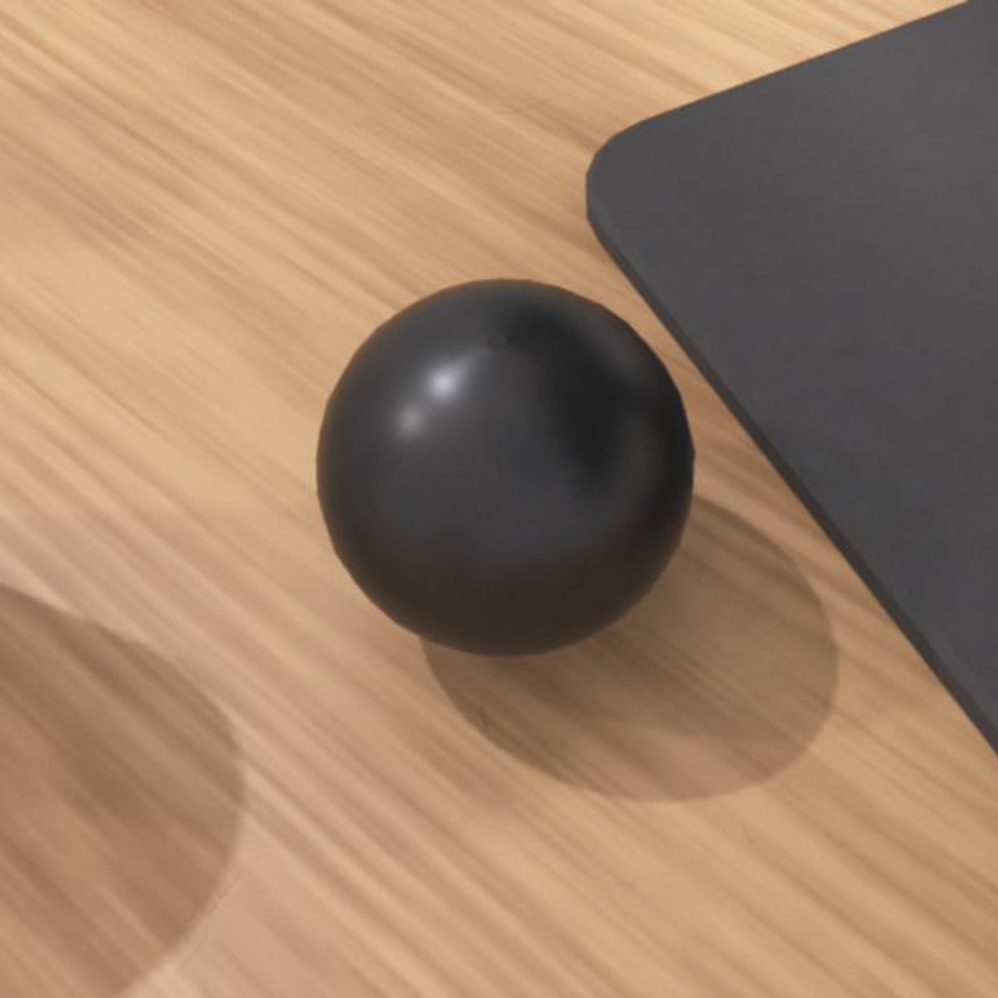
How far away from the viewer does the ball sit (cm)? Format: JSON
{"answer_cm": 22.5}
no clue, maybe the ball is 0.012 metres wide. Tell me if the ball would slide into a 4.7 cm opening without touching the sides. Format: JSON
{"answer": false}
